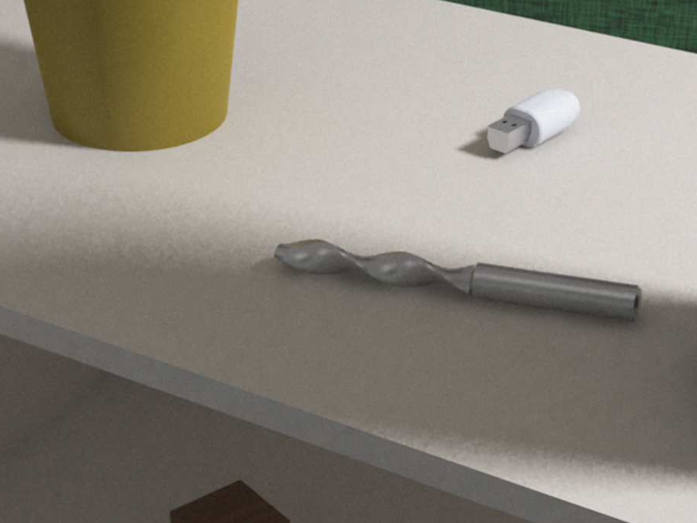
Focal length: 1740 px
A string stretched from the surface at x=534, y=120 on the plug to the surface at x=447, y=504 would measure 0.228 meters.
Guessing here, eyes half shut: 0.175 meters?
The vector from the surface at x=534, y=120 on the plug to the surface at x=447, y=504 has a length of 0.228 meters.
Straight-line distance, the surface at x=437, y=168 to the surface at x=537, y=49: 0.101 meters.
